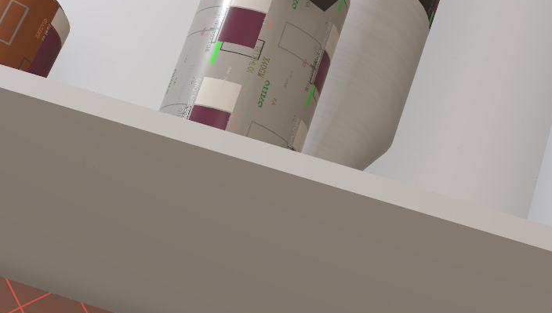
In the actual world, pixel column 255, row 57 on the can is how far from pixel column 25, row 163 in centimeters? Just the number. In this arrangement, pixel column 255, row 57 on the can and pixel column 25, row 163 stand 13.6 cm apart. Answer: 13.6
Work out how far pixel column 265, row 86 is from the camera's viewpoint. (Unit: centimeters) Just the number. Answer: 68.5
